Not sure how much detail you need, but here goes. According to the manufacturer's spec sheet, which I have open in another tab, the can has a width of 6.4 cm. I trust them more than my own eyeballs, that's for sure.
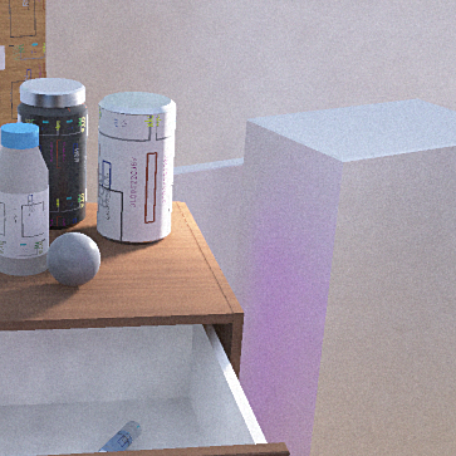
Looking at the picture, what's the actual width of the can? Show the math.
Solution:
Physical span = 6.4 cm (from the question)
Answer: 6.4 cm
